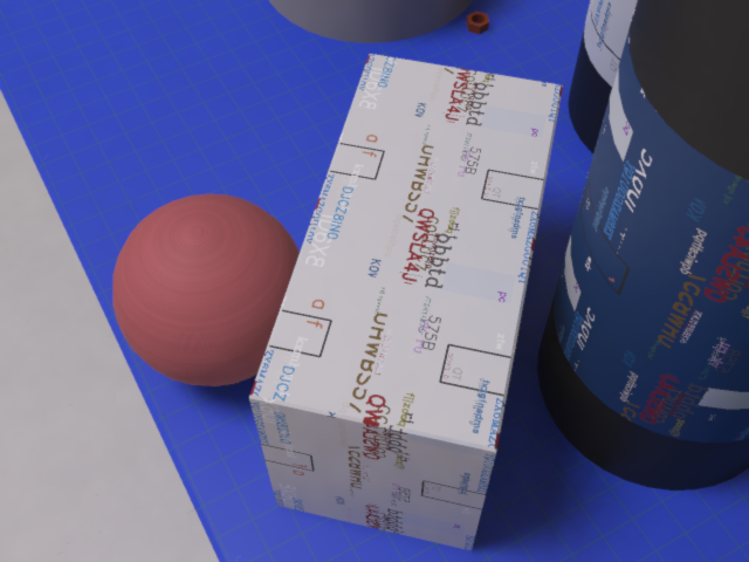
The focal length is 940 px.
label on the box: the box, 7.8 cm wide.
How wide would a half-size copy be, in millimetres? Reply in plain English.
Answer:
It works out to 39 mm.
